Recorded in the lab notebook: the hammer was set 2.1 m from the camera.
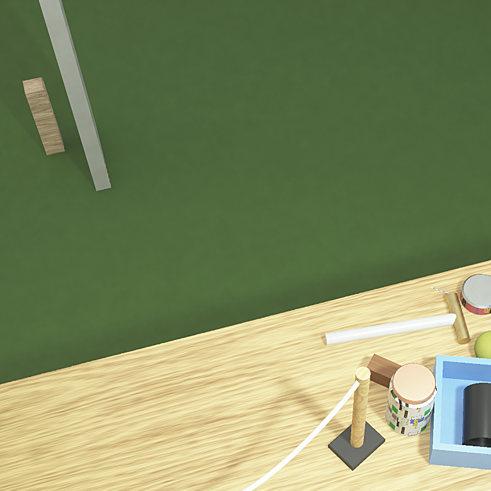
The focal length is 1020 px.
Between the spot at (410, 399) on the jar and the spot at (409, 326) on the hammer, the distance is 0.3 m.
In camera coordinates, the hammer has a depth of 2.1 m.
